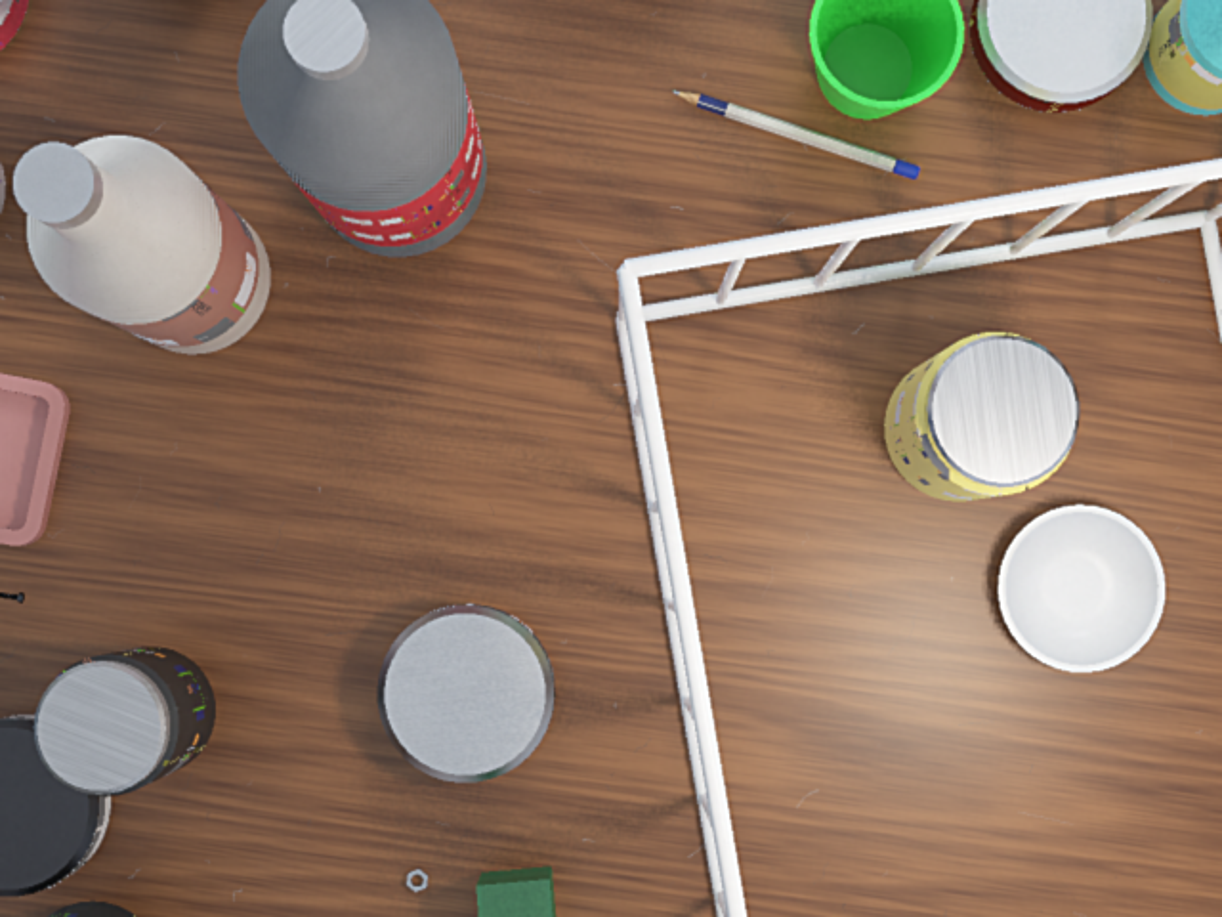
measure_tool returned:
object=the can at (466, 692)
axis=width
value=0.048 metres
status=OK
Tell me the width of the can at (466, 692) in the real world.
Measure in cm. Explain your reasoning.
Real size = 4.8 cm (as stated)
No estimate is needed, so the answer is 4.8 cm.
